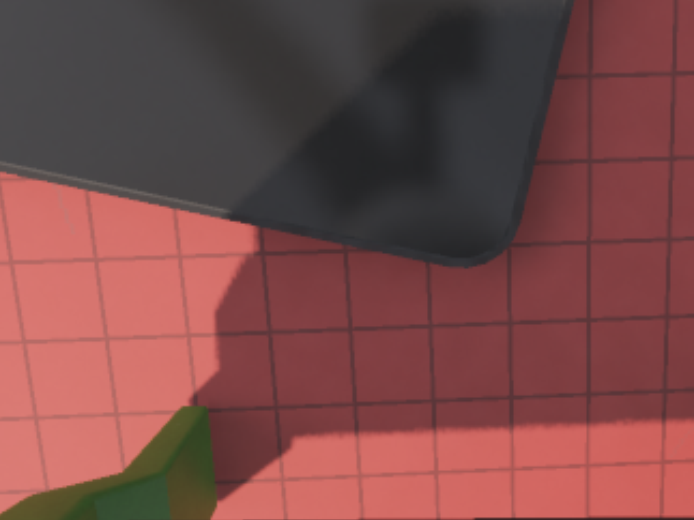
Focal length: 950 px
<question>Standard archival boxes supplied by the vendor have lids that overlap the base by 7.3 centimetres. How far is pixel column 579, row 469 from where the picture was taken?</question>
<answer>16.6 centimetres.</answer>
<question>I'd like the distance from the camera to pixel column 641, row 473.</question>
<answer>16.5 centimetres.</answer>
